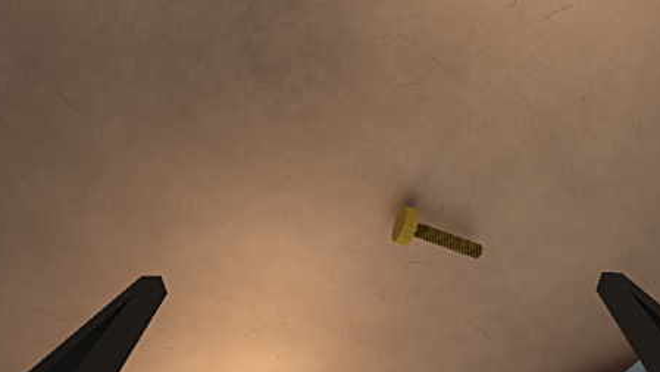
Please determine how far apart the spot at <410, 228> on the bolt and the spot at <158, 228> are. 83mm.
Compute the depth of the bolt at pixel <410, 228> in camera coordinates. 119mm.
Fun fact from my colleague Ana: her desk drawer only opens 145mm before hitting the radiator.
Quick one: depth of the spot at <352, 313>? 153mm.
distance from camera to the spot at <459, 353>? 158mm.
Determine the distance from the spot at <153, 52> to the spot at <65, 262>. 84mm.
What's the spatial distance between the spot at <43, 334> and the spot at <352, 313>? 119mm.
